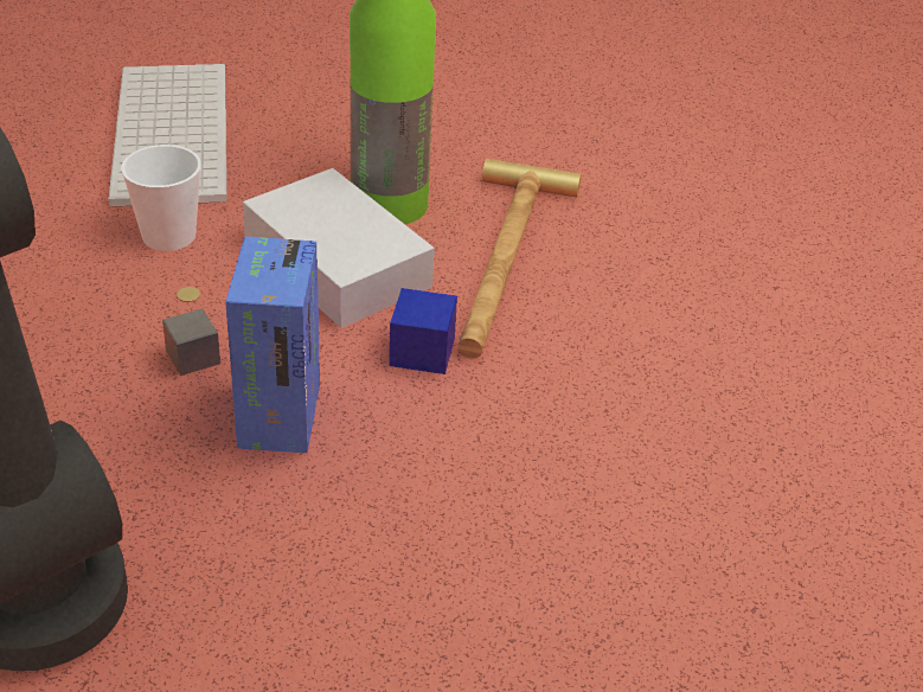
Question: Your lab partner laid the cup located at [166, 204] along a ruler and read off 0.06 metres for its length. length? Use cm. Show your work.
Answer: Real size ≈ 6.0 cm (as stated)
So the length is 6.0 cm.
